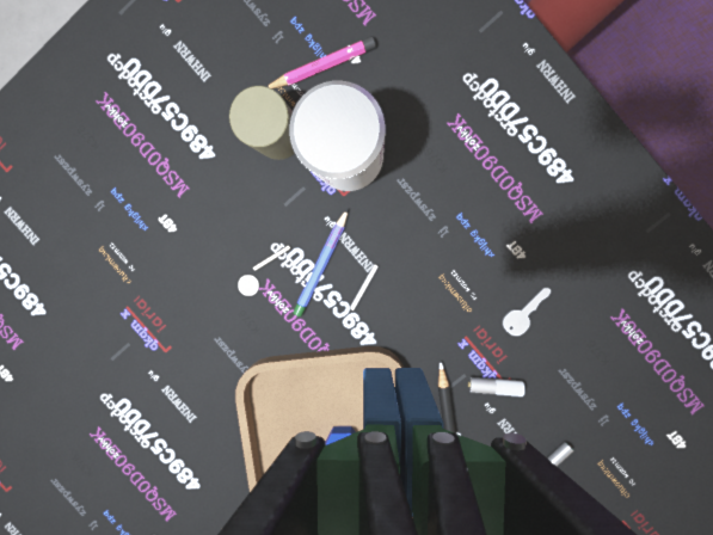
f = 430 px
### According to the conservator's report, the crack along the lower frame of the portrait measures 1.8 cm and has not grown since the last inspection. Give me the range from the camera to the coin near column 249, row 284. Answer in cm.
Looks like 42.4 cm.

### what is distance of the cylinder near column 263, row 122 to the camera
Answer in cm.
I'd say 34 cm.

